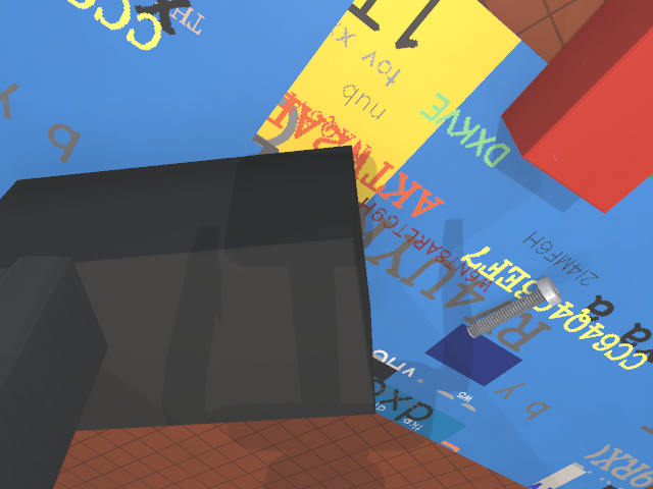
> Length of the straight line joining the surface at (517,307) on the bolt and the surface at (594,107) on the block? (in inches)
5.1
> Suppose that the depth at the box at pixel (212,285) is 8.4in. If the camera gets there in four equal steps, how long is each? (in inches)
2.1
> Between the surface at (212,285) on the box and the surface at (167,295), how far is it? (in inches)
0.7
